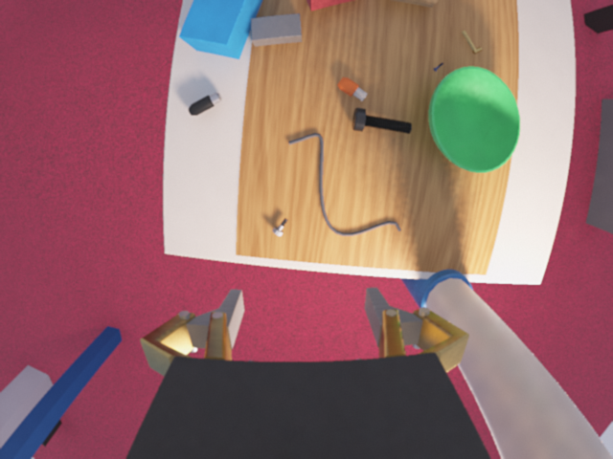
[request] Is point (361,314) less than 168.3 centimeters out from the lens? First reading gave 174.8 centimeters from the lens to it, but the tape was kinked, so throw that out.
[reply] Yes.
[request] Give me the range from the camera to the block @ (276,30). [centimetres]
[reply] 32.4
